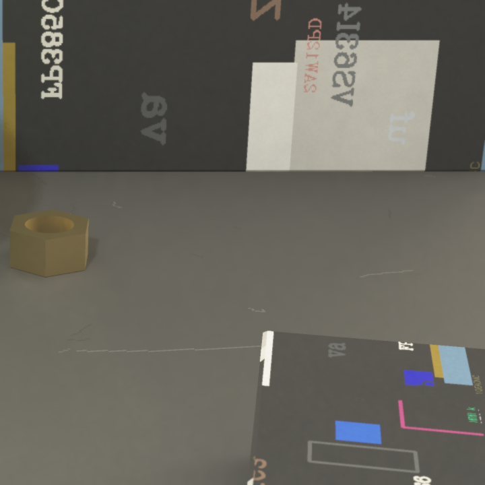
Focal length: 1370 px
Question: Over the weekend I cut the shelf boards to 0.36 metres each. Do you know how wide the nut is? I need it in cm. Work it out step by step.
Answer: Depth ≈ 34.6 cm
Edges: (9, 243), (87, 243)
Apparent size = 87 - 9 = 78 px
Physical size = depth · apparent size / focal length = 34.6 · 78 / 1370 = 2.0 cm
